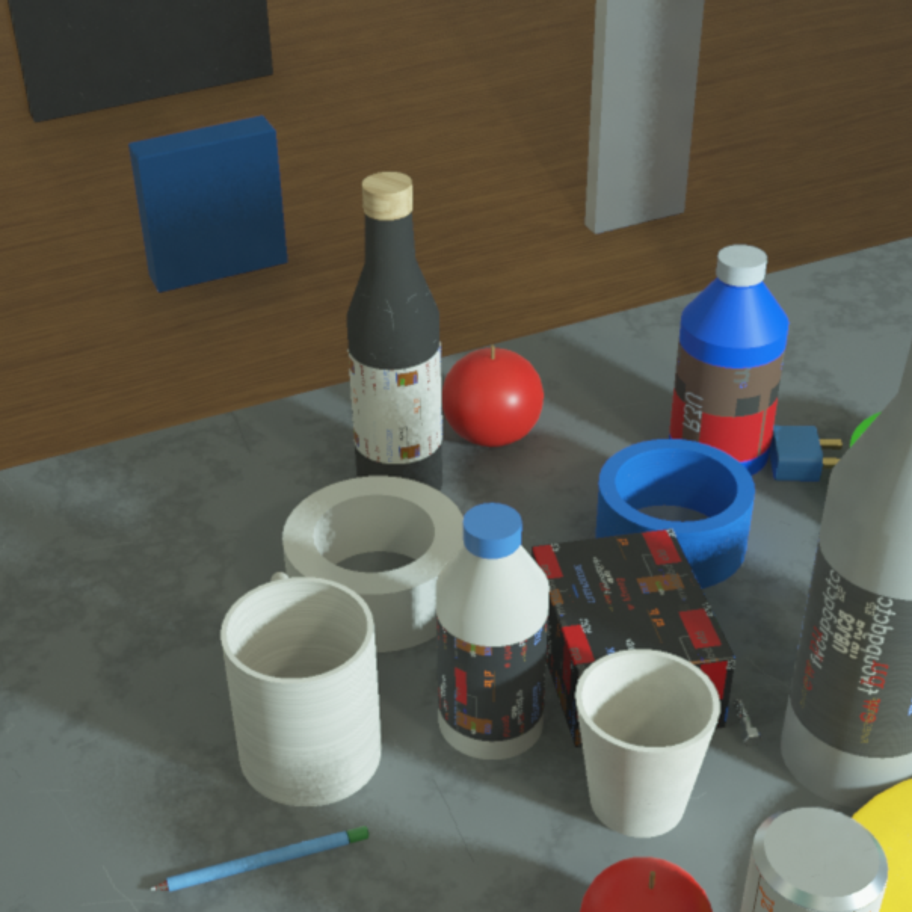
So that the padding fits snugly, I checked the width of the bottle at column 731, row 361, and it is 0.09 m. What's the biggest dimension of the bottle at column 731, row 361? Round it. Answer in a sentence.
The true length of the bottle at column 731, row 361, not its pixel size, is 0.18 m.
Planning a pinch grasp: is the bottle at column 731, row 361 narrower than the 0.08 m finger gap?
No.
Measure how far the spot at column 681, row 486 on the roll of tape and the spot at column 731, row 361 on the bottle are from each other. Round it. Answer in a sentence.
The Euclidean distance from the spot at column 681, row 486 on the roll of tape to the spot at column 731, row 361 on the bottle measures 0.12 m.
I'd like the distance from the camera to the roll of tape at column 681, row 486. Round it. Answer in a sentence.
The distance from the camera to the roll of tape at column 681, row 486 is 1.31 m.
